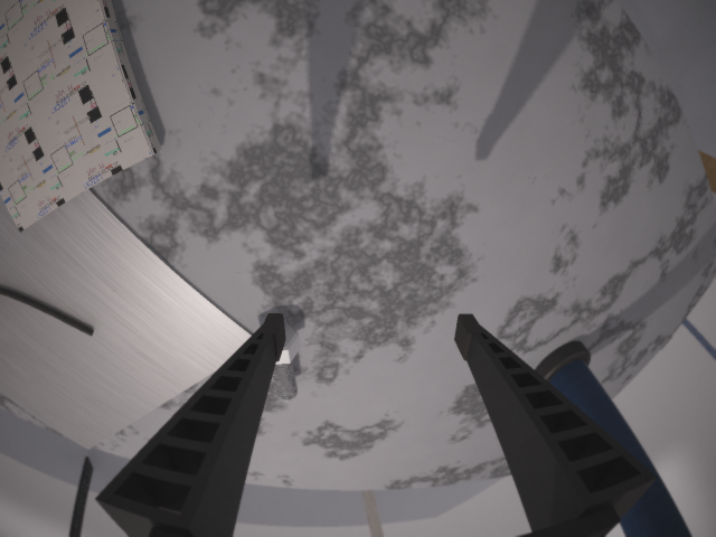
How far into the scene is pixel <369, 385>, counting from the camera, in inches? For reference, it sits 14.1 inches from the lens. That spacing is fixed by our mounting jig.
14.1 inches.
